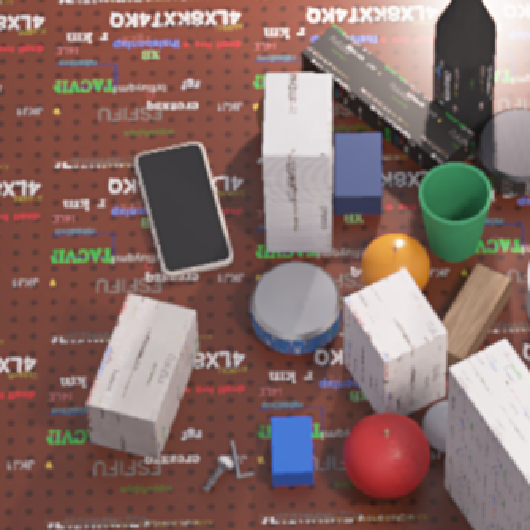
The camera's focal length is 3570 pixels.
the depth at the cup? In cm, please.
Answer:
340 centimetres.
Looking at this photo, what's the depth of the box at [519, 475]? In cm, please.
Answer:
304 centimetres.
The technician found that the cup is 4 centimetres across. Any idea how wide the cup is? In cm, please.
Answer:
4 centimetres.
